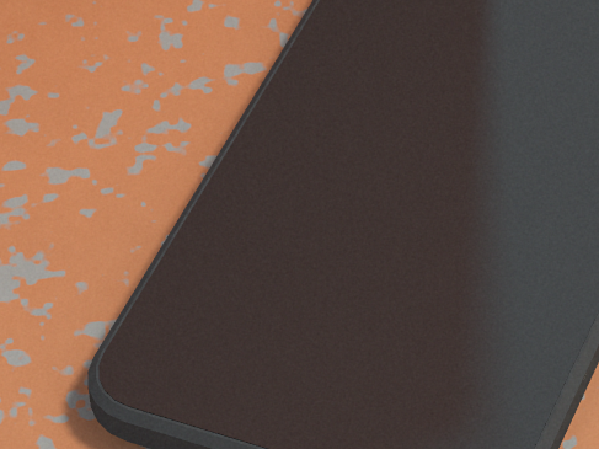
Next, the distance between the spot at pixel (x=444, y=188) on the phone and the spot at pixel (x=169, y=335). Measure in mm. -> 57 millimeters
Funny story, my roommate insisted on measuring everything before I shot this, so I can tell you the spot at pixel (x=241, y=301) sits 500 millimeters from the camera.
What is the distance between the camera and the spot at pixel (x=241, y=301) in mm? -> 500 millimeters
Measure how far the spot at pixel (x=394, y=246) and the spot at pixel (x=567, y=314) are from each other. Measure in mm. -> 33 millimeters
